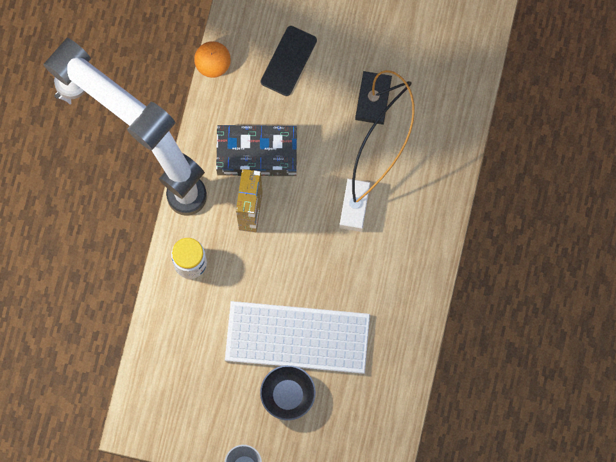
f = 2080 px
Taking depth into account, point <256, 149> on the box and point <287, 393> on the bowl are 1.7 feet apart.
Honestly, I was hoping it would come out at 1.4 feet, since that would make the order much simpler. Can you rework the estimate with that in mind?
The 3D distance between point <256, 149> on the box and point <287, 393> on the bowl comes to 1.7 feet.
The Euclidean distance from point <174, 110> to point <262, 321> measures 3.8 feet.
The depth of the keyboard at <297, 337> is 14.6 feet.
